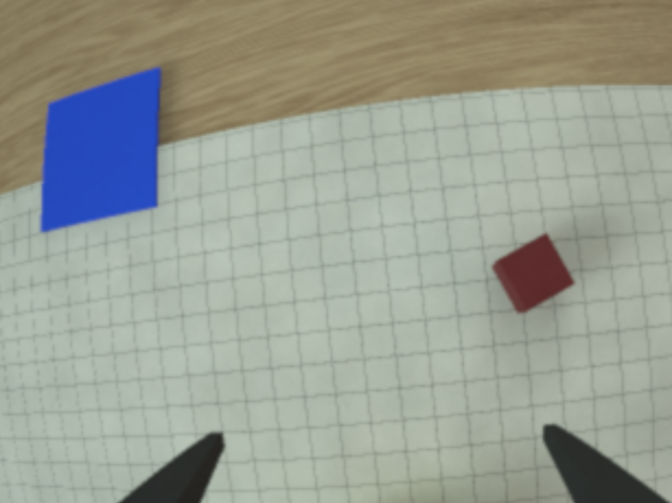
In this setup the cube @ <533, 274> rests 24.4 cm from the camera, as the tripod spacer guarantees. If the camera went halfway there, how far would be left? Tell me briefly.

That comes to 12.2 cm.

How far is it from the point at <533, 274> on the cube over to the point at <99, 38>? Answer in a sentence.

Going straight from the point at <533, 274> on the cube to the point at <99, 38> covers 34.6 cm.

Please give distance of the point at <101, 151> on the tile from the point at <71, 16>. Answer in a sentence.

The vector from the point at <101, 151> on the tile to the point at <71, 16> has a length of 14.2 cm.

